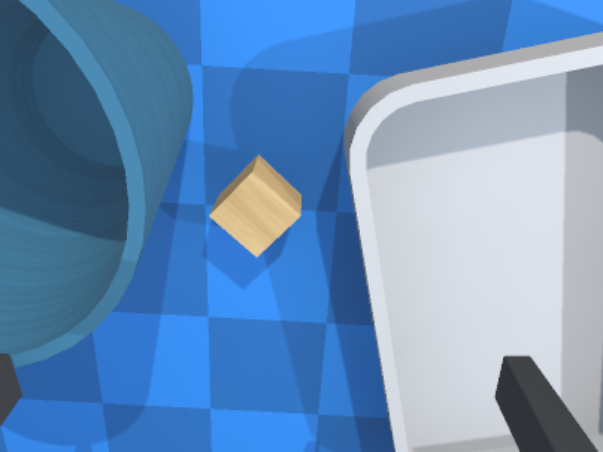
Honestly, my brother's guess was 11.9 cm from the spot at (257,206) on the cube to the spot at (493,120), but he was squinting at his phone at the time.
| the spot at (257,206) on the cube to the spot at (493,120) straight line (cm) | 9 |
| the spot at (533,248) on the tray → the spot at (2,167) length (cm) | 19.4 |
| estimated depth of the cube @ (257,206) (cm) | 18.4 |
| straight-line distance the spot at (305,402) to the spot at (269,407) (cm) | 1.8 |
